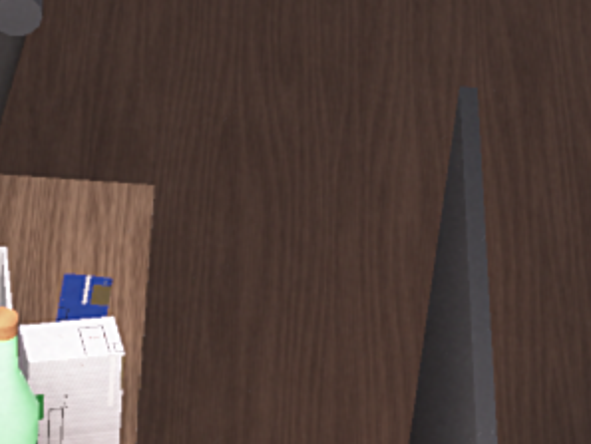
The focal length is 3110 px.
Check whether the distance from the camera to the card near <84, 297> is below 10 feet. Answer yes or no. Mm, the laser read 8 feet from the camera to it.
Yes
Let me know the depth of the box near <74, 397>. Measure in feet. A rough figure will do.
7
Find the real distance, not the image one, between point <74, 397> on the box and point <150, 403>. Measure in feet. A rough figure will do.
3
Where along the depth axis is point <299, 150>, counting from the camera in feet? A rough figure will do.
11
